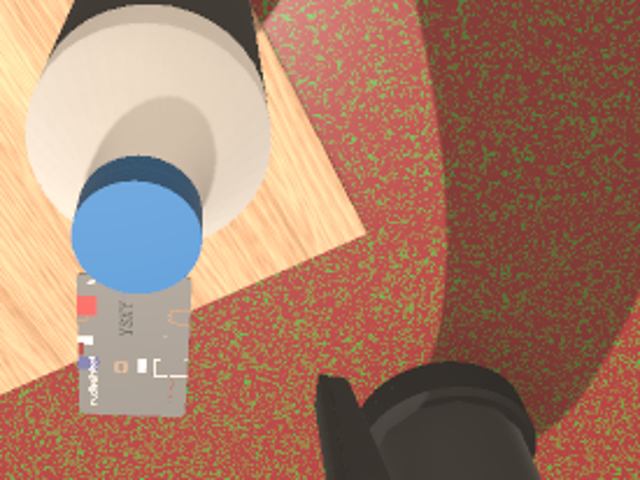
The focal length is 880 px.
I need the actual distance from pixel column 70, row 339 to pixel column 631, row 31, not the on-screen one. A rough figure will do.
0.28m.

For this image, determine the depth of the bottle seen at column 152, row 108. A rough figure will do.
0.21m.

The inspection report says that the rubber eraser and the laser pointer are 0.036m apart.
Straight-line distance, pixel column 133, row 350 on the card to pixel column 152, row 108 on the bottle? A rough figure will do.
0.23m.

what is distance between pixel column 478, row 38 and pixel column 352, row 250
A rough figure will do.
0.11m.

